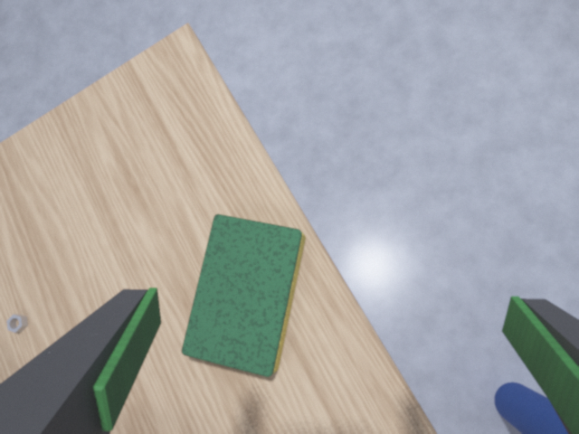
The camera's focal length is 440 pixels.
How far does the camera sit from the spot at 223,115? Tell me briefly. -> 36.1 cm.
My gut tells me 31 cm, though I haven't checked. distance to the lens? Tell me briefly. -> Maybe 36.1 cm.
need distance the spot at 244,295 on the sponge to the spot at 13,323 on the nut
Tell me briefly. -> roughly 20.2 cm
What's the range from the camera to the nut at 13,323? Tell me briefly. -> Roughly 35.3 cm.
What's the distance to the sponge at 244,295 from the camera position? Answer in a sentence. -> It's about 30.3 cm away.
